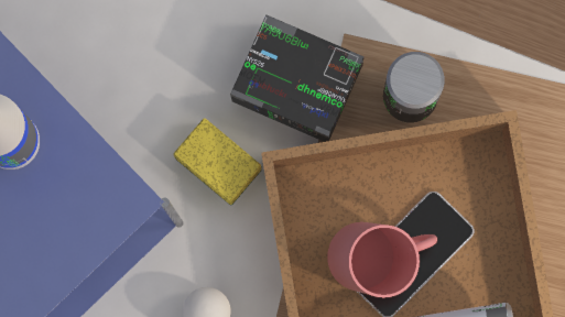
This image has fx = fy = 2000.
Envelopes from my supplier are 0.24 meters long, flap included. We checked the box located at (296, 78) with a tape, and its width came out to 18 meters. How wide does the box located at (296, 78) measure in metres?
It looks closer to 0.13 meters, so I'd double-check that 18 meters.
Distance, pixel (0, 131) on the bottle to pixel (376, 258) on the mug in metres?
Approximately 0.55 meters.
